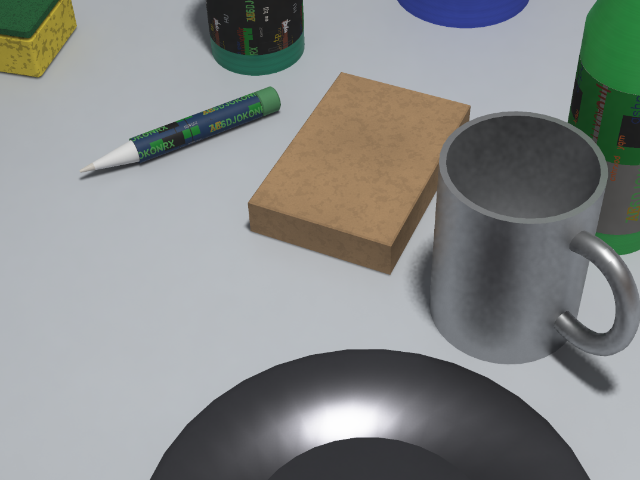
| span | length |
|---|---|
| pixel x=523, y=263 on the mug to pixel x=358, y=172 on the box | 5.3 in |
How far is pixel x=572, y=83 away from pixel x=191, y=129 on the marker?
8.8 in
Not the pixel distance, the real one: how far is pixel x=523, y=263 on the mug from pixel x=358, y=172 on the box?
5.3 in
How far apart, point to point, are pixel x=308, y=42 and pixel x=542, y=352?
10.7 in
